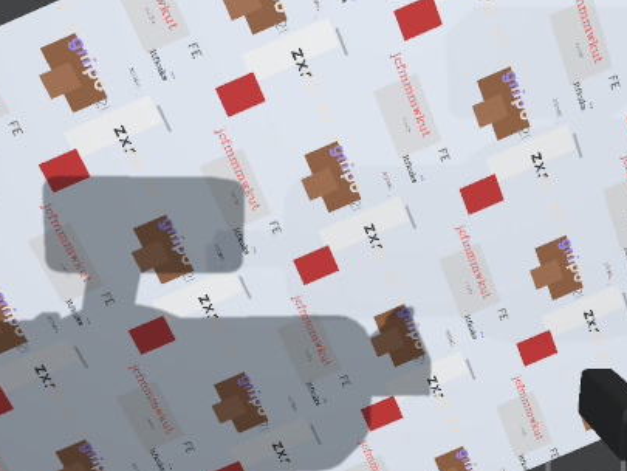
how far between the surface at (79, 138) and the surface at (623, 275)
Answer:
That's roughly 18.7 cm.
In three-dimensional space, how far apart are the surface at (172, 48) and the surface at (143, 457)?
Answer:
About 13.9 cm, straight-line.
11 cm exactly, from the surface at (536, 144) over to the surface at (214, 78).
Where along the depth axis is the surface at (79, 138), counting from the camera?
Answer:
That's 20.2 cm.
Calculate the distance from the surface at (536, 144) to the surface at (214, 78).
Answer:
Straight line: 11 cm.
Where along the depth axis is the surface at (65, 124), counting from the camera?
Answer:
20.1 cm.
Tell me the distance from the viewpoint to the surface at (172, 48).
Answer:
That's 19.7 cm.
